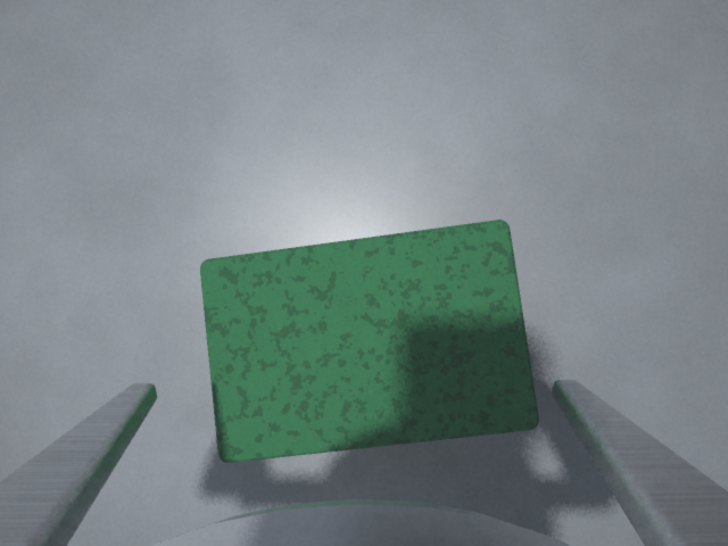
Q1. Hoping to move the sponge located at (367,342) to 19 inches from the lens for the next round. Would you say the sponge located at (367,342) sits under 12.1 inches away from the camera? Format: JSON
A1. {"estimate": true}

